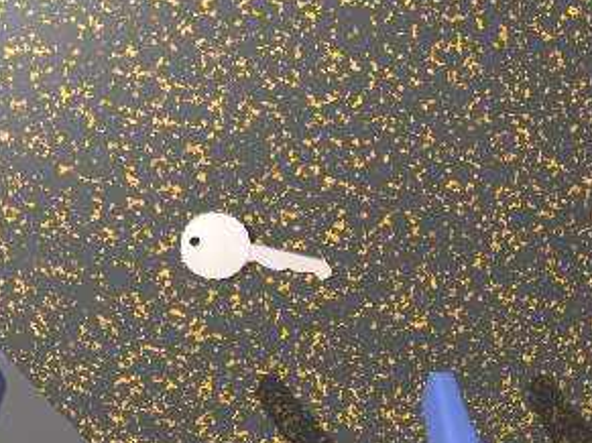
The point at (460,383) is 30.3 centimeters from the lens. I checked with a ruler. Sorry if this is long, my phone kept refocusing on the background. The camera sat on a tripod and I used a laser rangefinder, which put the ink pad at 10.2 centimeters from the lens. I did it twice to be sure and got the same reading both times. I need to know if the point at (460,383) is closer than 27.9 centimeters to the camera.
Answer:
no
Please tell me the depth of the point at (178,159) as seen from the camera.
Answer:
Depth: 25.9 centimeters.
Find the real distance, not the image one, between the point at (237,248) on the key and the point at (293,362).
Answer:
It comes to 6.5 centimeters.
